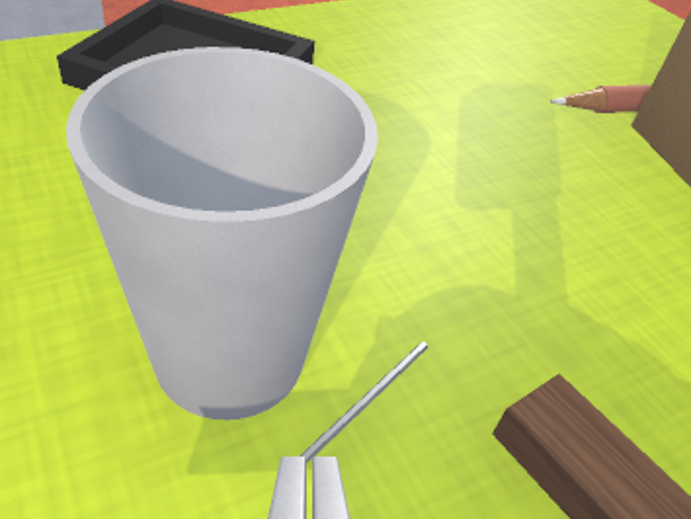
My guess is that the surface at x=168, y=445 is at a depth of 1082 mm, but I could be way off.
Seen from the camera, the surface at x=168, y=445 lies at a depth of 186 mm.
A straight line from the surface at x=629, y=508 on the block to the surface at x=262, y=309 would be 113 mm long.
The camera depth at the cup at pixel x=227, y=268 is 133 mm.
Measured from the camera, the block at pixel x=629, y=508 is 173 mm away.
